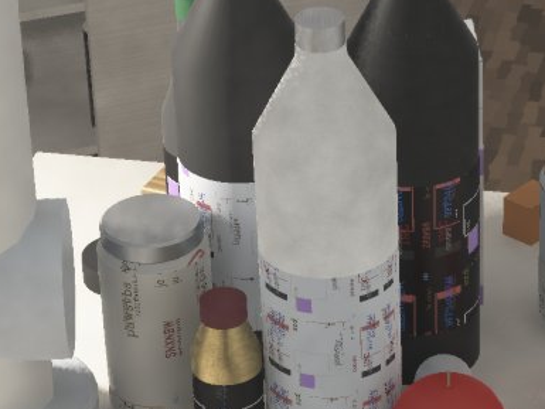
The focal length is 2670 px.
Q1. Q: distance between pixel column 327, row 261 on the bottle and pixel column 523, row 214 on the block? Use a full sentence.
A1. Measured in 3D, the distance from pixel column 327, row 261 on the bottle to pixel column 523, row 214 on the block is 1.1 feet.

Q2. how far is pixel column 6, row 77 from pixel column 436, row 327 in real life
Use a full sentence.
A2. The Euclidean distance from pixel column 436, row 327 to pixel column 6, row 77 measures 1.2 feet.

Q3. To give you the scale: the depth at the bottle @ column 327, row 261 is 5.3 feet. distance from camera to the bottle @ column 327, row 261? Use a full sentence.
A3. The bottle @ column 327, row 261 has a depth from the camera of 5.3 feet.

